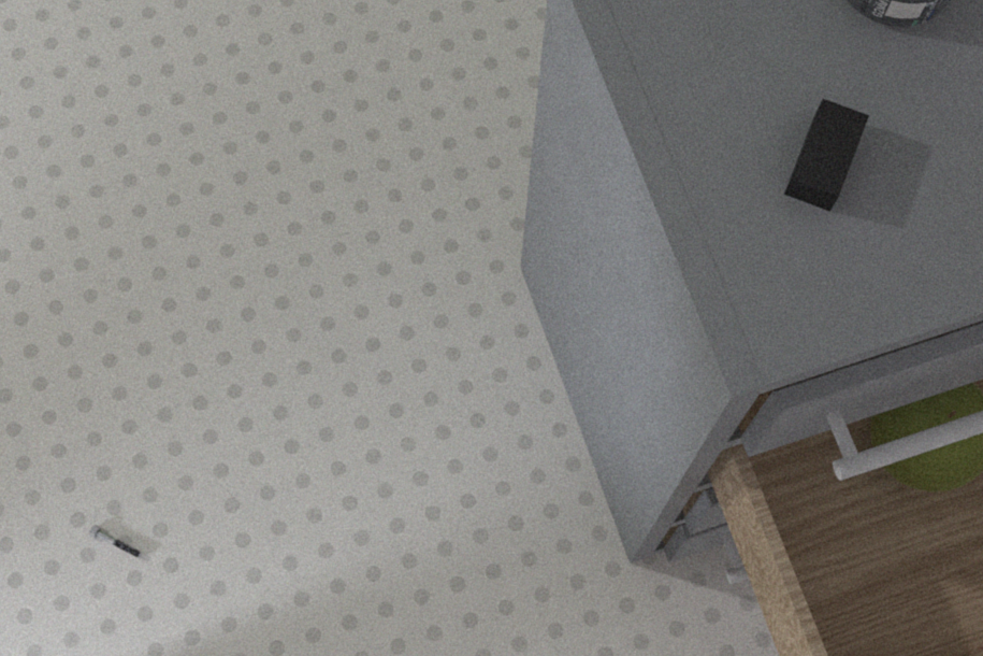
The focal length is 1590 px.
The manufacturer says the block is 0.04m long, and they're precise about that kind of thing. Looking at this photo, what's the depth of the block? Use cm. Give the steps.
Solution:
Physical size = 4.0 cm, as given
Edge pixels: (808, 202), (845, 107)
Size in pixels = √((845 − 808)² + (202 − 107)²) = 102 px
Depth = focal length × physical size ÷ size in pixels = 1590 × 4.0 ÷ 102 = 62.4 cm
